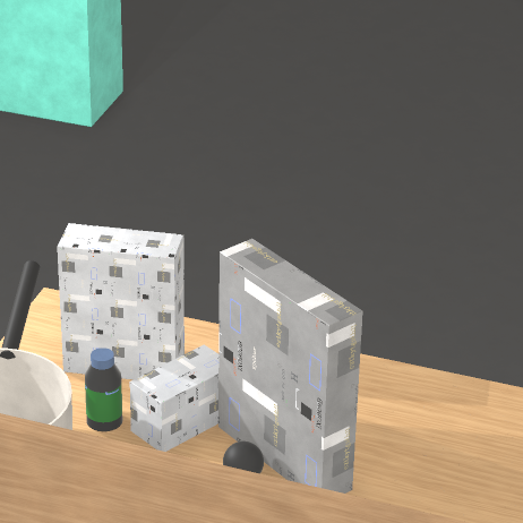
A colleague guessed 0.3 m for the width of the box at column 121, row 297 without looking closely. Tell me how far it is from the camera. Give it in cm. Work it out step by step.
True size ≈ 16.4 cm
Edge pixels: (60, 301), (183, 301)
Size in the image = 183 - 60 = 123 px
Focal length ≈ 1900 px
Distance = focal length · true size / size in the image = 1900 · 16.4 / 123 = 253.3 cm
